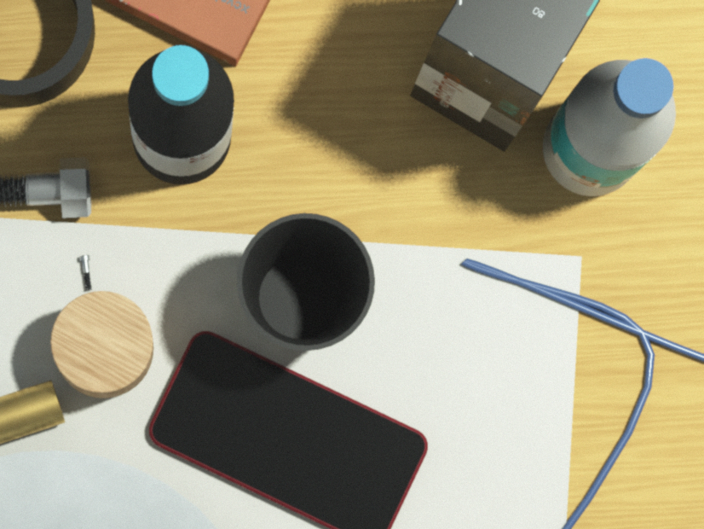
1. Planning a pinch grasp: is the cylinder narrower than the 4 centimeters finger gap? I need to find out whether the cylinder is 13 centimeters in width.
Nope
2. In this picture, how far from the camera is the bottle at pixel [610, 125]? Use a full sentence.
The range from the camera to the bottle at pixel [610, 125] is 179 centimeters.
